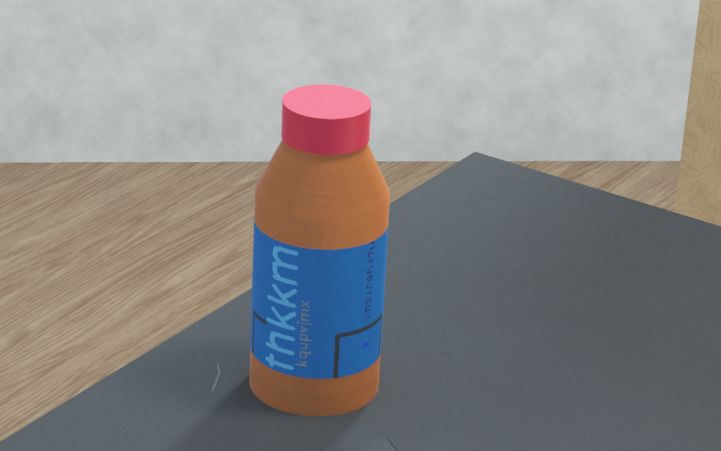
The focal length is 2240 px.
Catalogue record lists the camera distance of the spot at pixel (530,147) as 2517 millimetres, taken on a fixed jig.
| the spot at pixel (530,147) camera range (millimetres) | 2517 |
